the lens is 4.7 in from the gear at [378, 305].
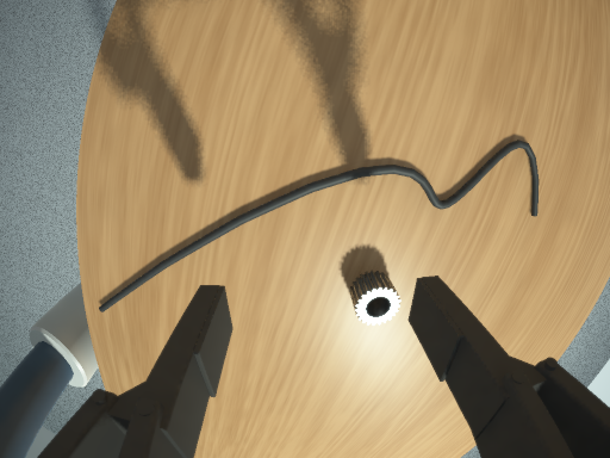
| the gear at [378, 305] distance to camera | 4.7 in. |
